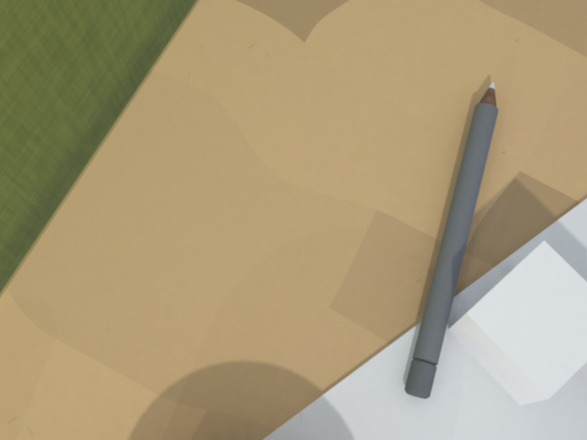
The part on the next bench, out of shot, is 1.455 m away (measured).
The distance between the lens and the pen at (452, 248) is 0.288 m.
